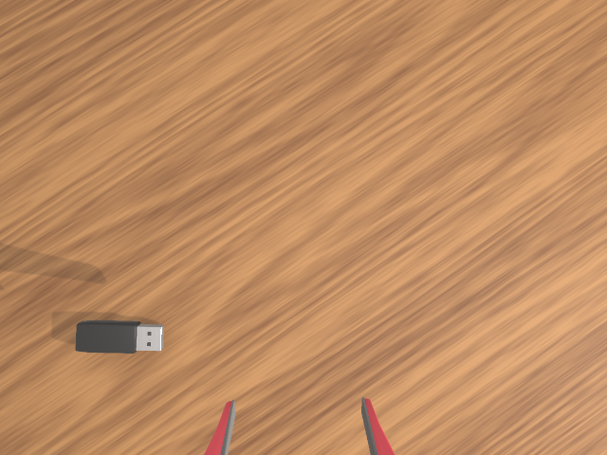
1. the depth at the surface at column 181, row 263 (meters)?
0.183 meters
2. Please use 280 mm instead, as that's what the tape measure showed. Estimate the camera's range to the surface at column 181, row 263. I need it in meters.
0.28 meters
